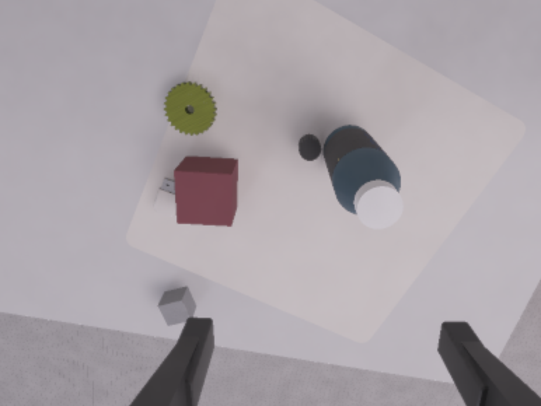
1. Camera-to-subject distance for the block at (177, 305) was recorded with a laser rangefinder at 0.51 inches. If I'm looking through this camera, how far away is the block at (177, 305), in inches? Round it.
Roughly 18 inches. The 0.51 inches figure must have the wrong number or unit.
